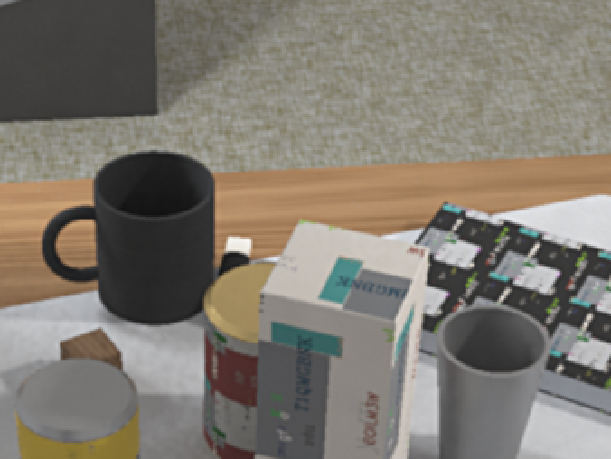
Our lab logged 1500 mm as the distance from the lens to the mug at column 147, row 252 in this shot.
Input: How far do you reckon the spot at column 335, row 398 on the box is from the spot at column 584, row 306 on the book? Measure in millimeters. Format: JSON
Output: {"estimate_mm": 415}
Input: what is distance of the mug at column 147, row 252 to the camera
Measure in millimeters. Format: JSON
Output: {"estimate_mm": 1500}
